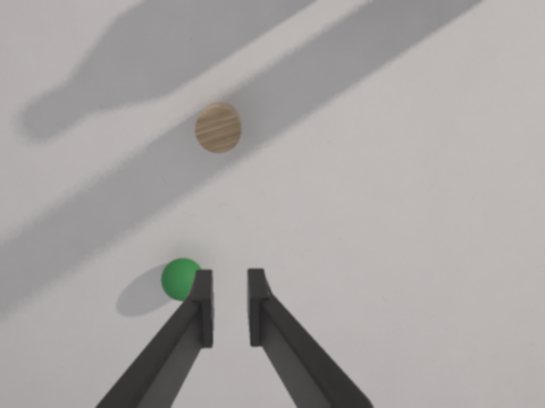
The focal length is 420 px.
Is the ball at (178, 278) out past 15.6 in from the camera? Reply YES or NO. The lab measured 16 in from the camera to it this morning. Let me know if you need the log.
YES.
